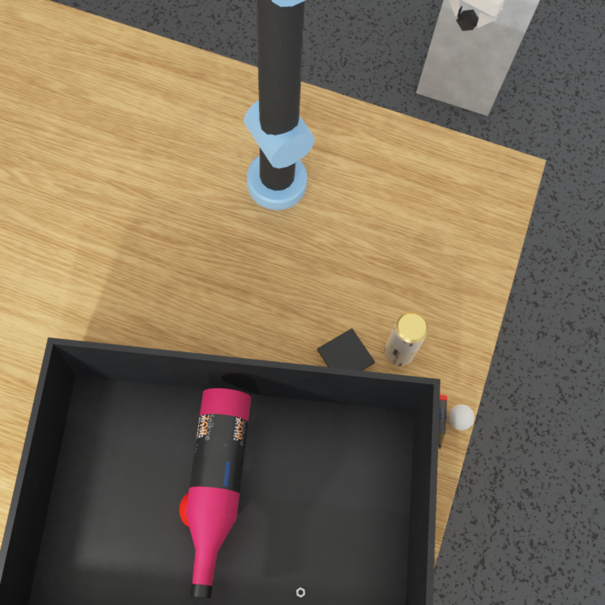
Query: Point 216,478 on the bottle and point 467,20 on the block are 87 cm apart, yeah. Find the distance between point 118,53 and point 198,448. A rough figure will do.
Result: 86 cm
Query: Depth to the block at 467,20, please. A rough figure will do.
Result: That's 141 cm.
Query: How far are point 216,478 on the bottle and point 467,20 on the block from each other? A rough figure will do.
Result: I get 87 cm.
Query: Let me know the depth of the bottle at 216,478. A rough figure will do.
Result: The camera is 121 cm from the bottle at 216,478.
